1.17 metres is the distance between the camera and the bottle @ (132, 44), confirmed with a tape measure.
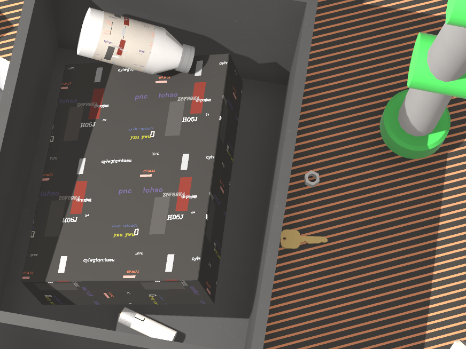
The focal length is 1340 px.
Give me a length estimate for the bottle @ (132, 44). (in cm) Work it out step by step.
Depth = 117.0 cm (as stated)
Edges: (81, 30), (192, 60)
Span in the image = √((192 − 81)² + (60 − 30)²) = 115 px
Actual span = depth × span in the image / focal length = 117.0 × 115 / 1340 = 10.0 cm
